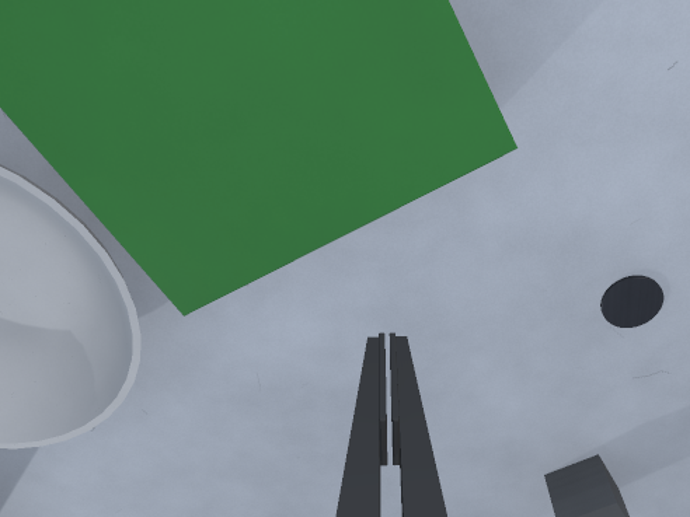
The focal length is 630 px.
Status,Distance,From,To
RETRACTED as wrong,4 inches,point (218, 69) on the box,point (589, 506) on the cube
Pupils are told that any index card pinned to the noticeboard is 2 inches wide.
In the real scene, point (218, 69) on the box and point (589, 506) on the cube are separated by 9 inches, point to point.
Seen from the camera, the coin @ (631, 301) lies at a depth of 10 inches.
